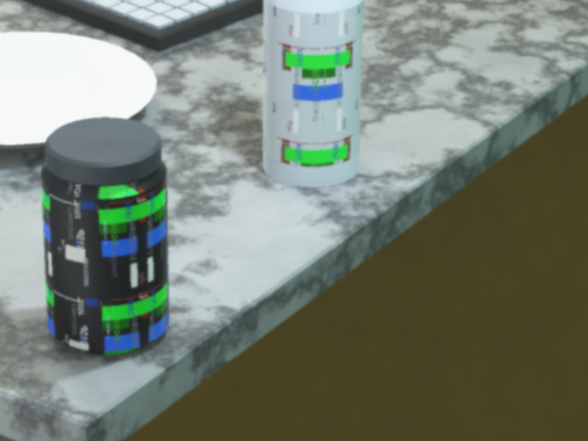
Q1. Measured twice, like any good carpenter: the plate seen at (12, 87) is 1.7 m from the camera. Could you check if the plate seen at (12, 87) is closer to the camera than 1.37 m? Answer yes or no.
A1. no

